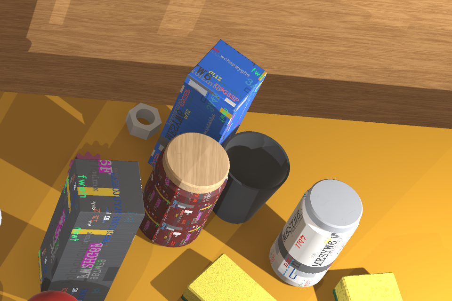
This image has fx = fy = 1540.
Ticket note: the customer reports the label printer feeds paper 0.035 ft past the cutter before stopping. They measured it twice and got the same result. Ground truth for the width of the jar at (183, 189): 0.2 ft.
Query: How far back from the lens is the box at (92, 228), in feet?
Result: The depth is 4 ft.
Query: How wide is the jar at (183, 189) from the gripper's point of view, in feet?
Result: 0.2 ft, as you mentioned.
